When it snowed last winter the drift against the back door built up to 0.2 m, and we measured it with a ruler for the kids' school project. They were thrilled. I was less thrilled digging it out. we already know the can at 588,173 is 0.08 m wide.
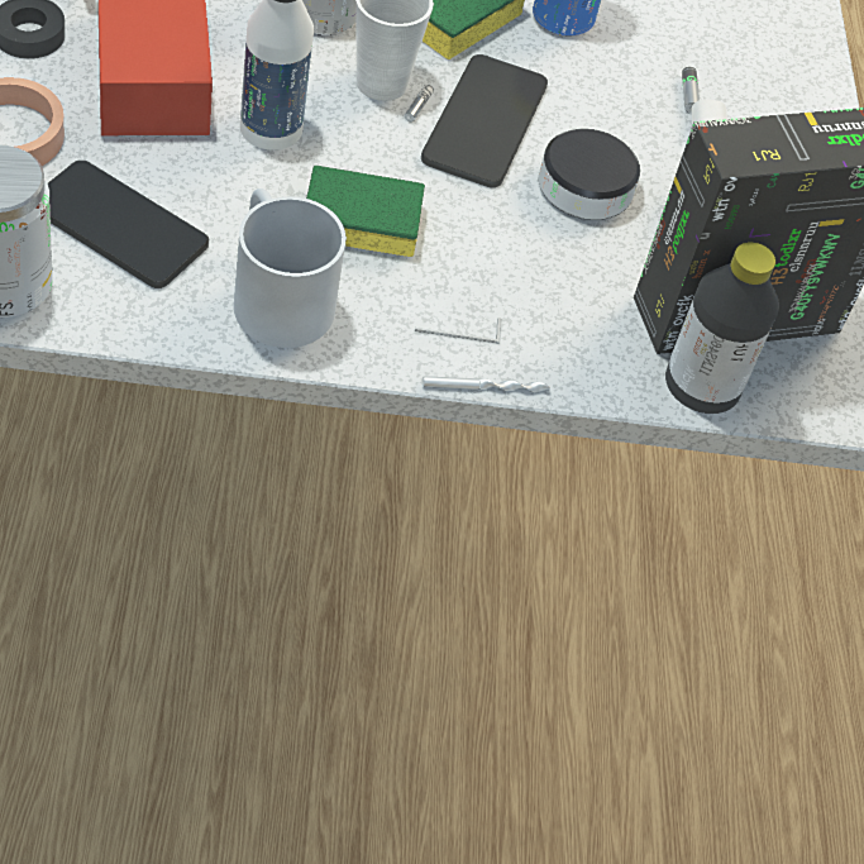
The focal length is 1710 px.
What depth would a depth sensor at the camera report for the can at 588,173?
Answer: 1.41 m.
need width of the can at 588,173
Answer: 0.08 m.
